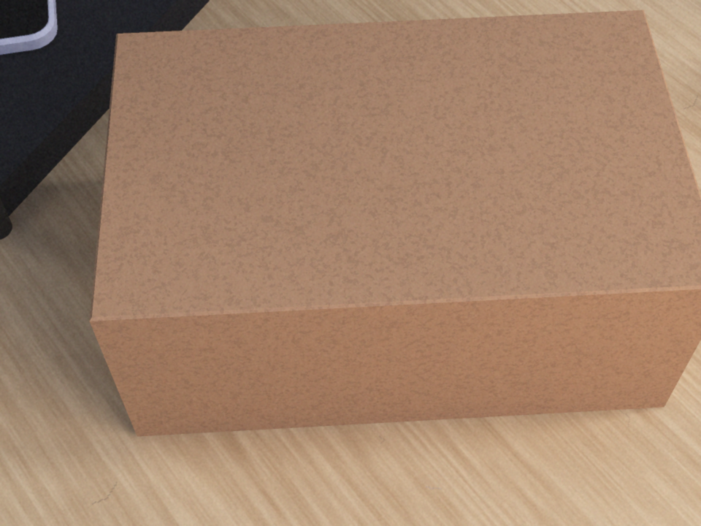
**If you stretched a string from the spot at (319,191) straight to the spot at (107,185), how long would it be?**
6.5 centimeters

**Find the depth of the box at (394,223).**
31.3 centimeters

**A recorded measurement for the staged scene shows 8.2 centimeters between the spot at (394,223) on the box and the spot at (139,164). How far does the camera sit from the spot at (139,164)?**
32.6 centimeters

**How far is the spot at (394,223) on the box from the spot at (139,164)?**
8.2 centimeters

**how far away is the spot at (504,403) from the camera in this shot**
35.4 centimeters

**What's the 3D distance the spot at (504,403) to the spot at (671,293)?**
7.7 centimeters

